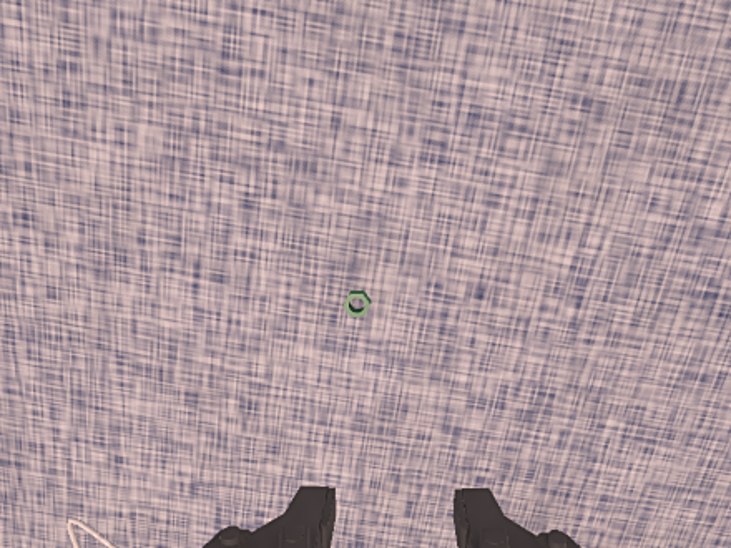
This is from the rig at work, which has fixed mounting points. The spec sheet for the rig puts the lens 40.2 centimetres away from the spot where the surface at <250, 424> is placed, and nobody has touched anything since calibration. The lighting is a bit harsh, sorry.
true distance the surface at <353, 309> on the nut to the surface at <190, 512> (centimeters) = 24.4
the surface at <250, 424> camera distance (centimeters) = 40.2
